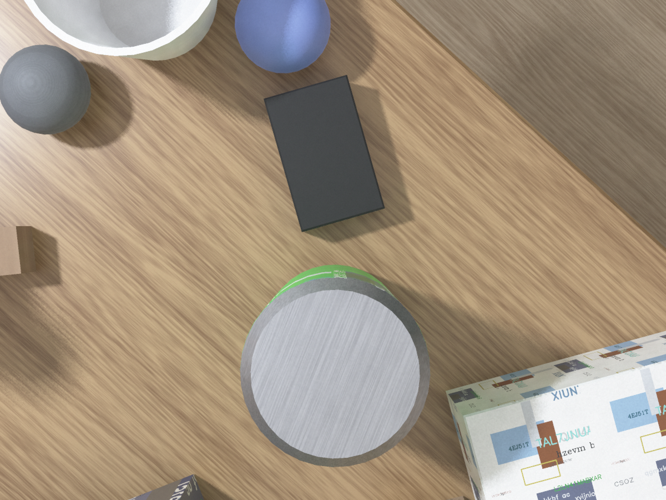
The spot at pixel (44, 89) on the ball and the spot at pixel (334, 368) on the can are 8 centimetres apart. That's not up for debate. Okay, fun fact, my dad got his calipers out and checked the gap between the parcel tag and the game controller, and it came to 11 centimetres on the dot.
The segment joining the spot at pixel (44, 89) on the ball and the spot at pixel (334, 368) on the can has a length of 8 centimetres.
